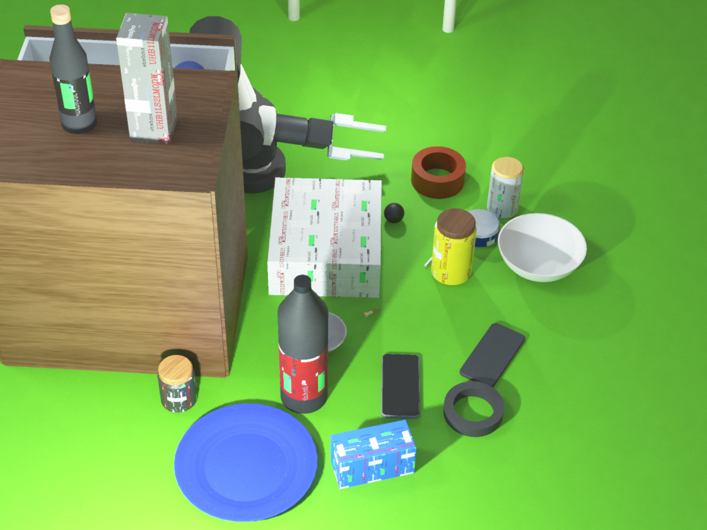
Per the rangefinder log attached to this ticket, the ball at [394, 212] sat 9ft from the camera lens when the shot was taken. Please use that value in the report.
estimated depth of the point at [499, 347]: 8.3ft
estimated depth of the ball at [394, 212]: 9ft
